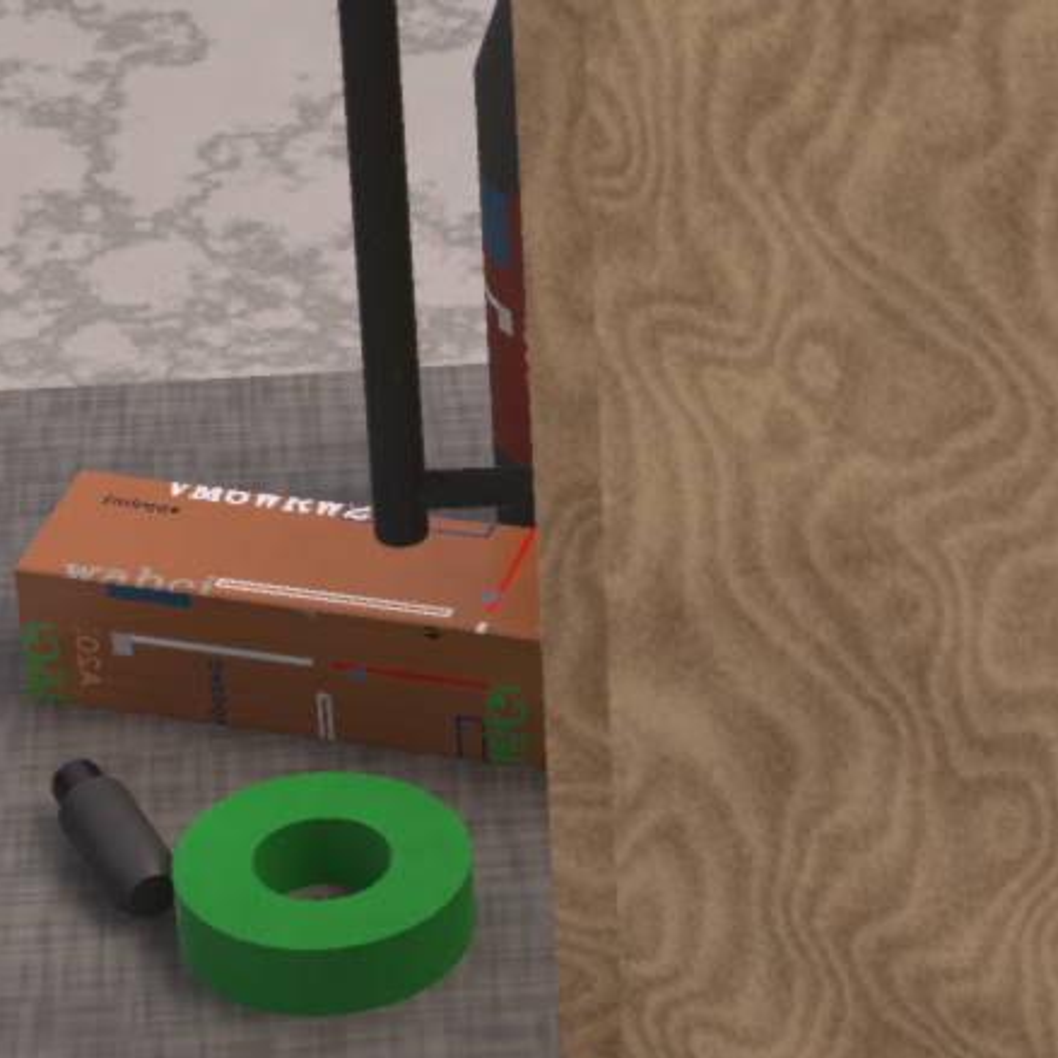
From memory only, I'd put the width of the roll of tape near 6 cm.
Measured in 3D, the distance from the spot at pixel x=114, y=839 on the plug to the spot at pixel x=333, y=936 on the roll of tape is 7 cm.
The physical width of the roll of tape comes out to 7 cm.
